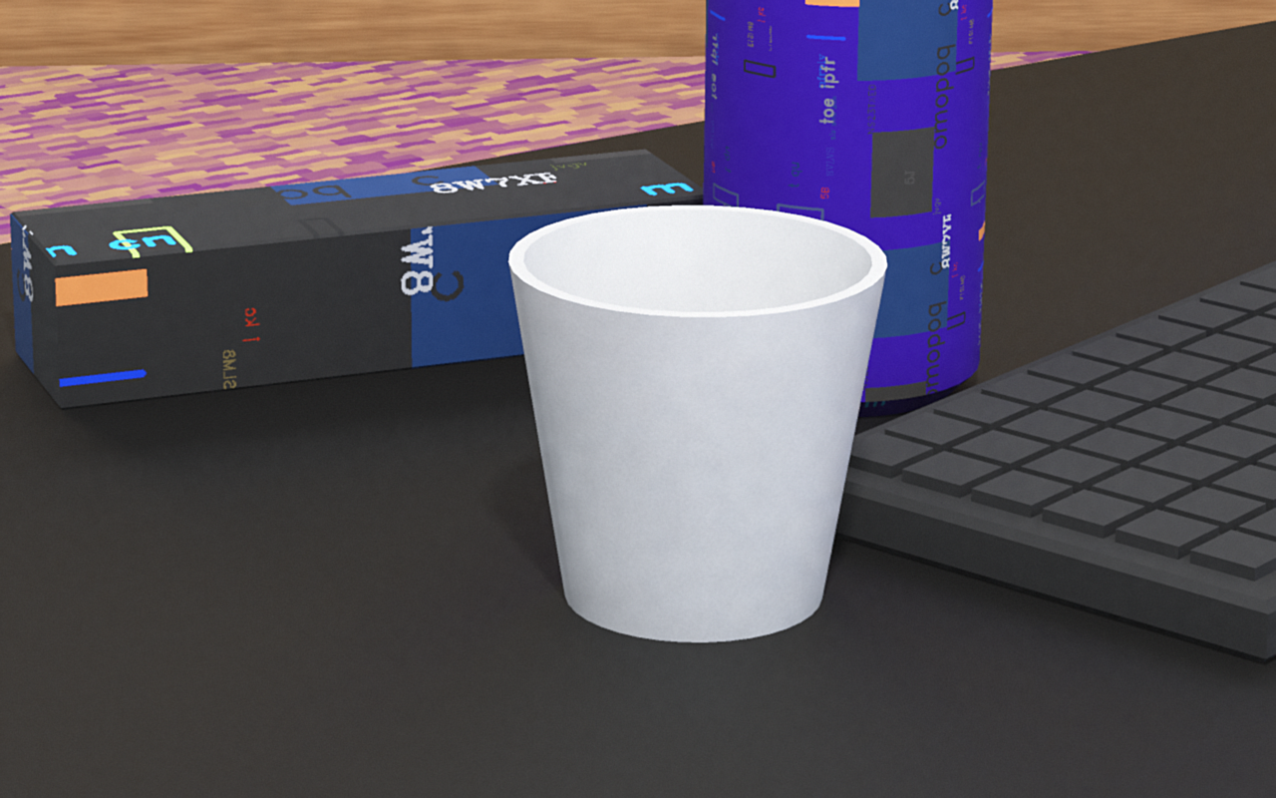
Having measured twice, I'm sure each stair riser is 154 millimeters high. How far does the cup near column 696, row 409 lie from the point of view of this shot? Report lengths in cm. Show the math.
True size ≈ 6.7 cm
Endpoints: (536, 423), (855, 423)
Apparent size = 855 − 536 = 319 px
Focal length ≈ 4080 px
Depth = focal length × true size ÷ apparent size = 4080 × 6.7 ÷ 319 = 85.7 cm
